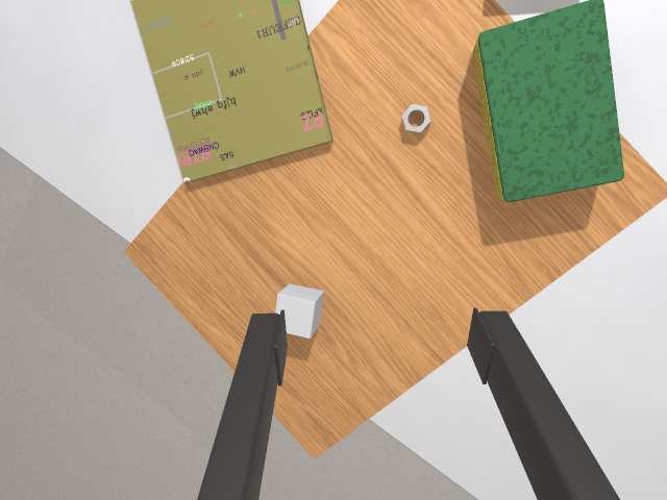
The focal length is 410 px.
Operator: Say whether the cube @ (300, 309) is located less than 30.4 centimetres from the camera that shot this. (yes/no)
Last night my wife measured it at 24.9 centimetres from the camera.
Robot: yes
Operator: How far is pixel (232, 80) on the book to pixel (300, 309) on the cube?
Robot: Straight line: 14.4 centimetres.
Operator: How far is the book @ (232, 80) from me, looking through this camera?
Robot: The depth is 24.9 centimetres.
